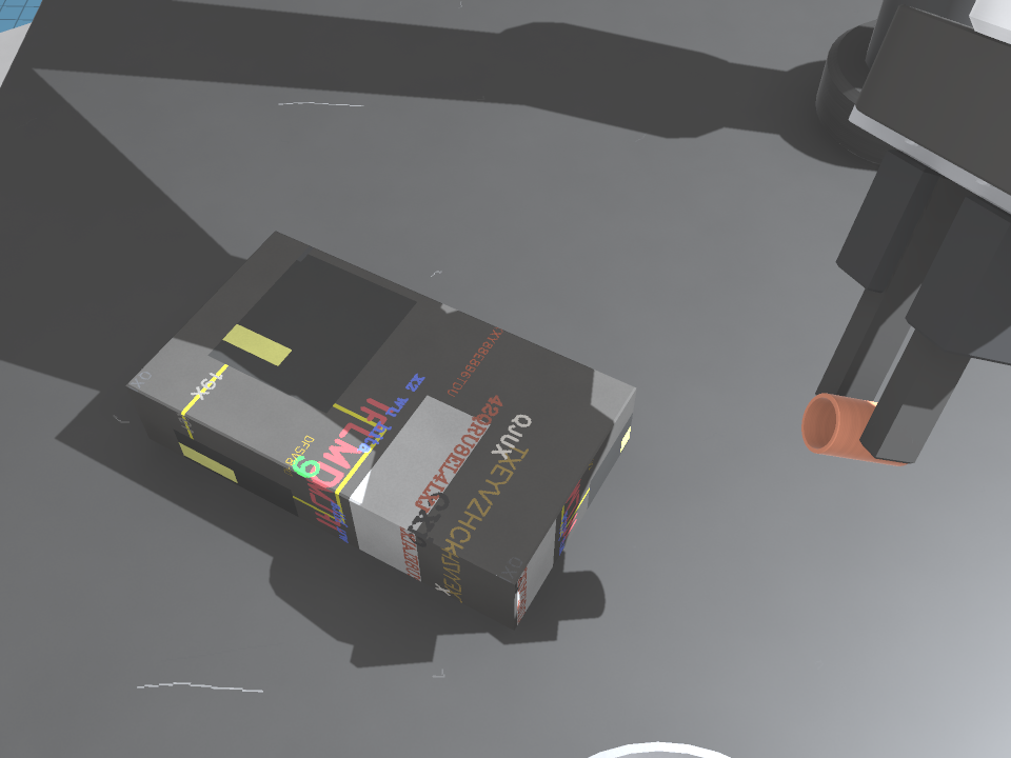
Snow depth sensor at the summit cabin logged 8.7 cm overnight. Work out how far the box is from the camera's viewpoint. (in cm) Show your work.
Actual size: about 17.9 cm
Endpoints: (198, 311), (584, 513)
Apparent size = sqrt((584 - 198)^2 + (513 - 311)^2) = 436 px
Focal length: about 1120 px
Distance = focal length * actual size / apparent size = 1120 * 17.9 / 436 = 46.0 cm
